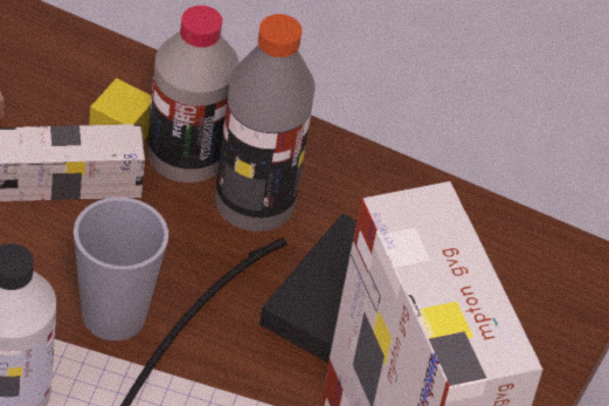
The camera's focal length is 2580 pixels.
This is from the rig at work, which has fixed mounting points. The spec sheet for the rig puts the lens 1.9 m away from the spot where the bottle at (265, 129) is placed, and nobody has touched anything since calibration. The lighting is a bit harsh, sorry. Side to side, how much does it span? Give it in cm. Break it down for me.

Distance from the camera = 190.0 cm (as stated)
Opposite edges: (226, 115), (308, 129)
Size in pixels = √((308 − 226)² + (129 − 115)²) = 83 px
Actual size = distance from the camera × size in pixels / focal length = 190.0 × 83 / 2580 = 6.1 cm
